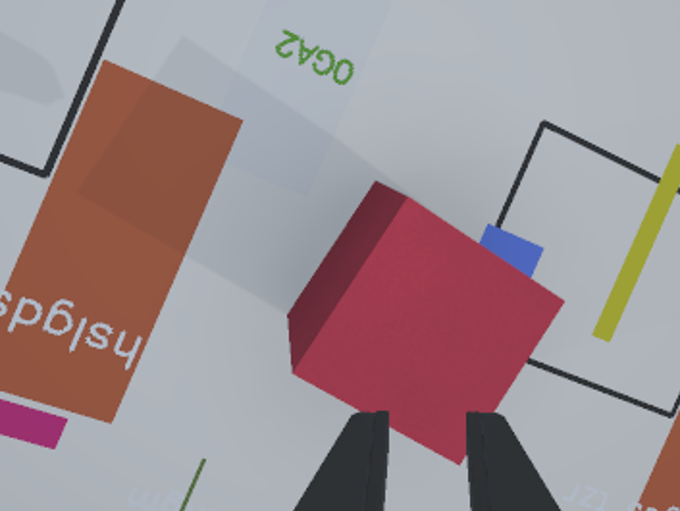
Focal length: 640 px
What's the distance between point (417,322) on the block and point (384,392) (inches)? 0.6 inches
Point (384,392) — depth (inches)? 5 inches
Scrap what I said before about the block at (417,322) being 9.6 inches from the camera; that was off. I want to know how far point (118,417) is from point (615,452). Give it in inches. 5.2 inches
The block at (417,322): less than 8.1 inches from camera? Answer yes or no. yes
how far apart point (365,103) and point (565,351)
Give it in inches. 3.4 inches
